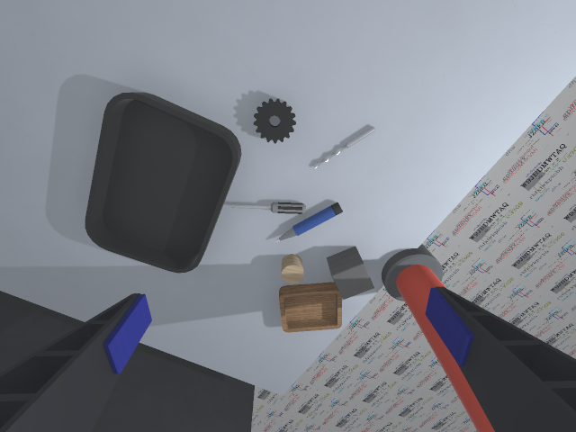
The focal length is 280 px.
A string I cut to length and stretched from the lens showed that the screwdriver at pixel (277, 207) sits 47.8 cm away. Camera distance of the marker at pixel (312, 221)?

~49 cm.

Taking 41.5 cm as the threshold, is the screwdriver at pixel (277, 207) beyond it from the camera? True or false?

True.

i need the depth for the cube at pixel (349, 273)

~48.7 cm.

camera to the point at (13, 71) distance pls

~40.1 cm.

